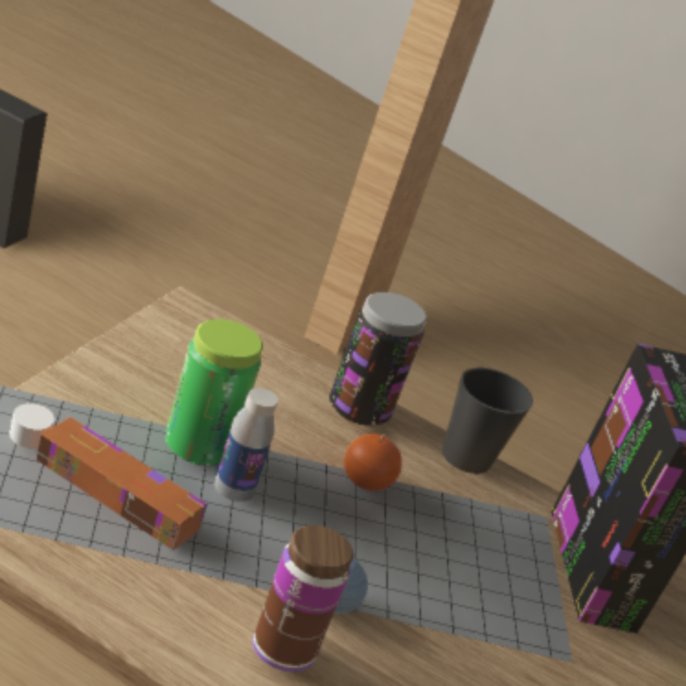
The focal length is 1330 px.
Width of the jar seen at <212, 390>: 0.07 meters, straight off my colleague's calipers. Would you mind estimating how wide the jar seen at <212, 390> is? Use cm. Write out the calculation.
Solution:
Physical size = 7.0 cm (your figure)
Answer: 7.0 cm
